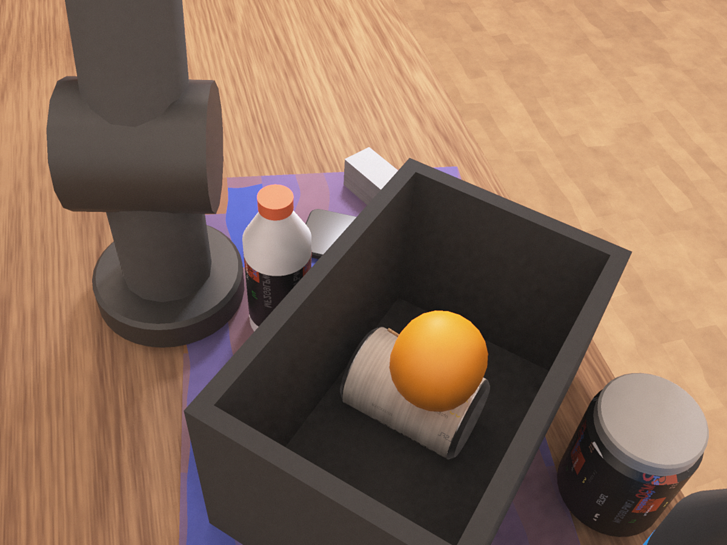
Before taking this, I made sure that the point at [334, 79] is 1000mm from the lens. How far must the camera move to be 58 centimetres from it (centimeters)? 42
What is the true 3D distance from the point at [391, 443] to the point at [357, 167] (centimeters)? 31.5
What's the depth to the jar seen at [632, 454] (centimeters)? 52.7
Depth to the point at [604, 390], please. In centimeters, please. 56.1
